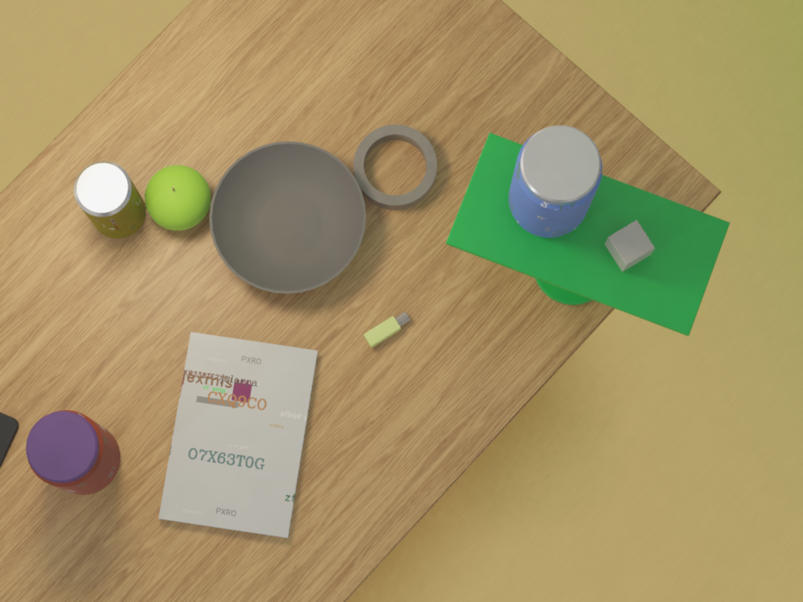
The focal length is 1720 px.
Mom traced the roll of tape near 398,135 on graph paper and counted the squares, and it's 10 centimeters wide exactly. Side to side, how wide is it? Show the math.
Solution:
Real size = 10.0 cm, as given
Answer: 10.0 cm
